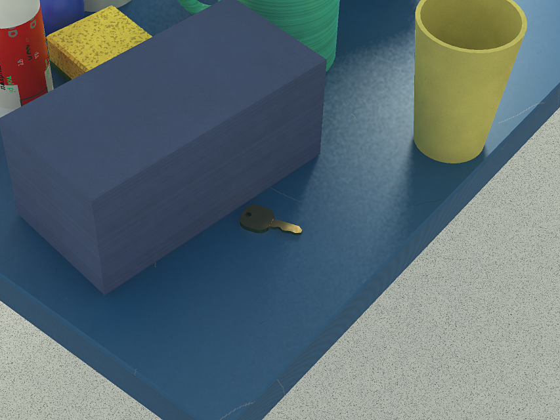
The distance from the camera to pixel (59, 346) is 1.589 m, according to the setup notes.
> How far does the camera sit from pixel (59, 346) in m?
1.589 m
